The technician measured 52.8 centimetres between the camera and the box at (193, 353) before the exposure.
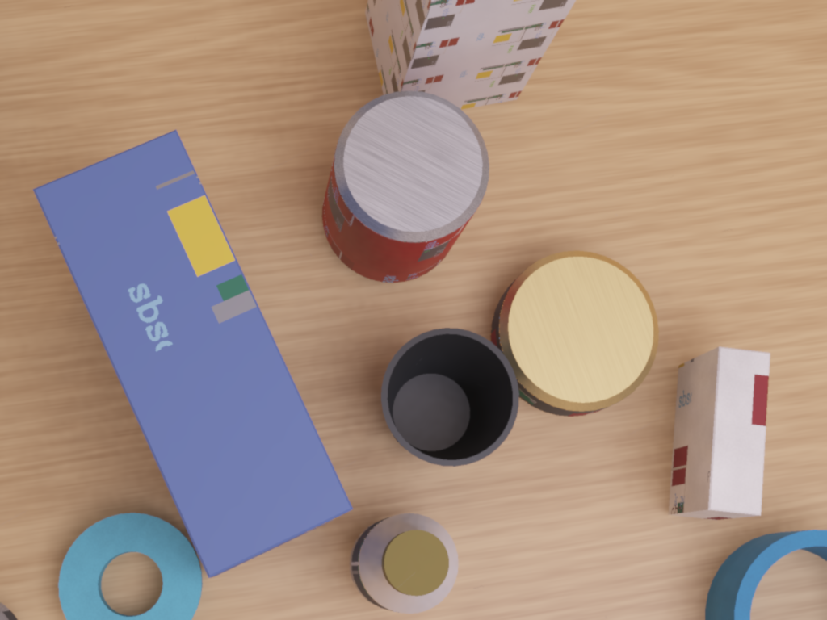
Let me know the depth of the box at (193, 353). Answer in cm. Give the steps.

Distance: about 52.8 cm (your figure)
Answer: 52.8 cm
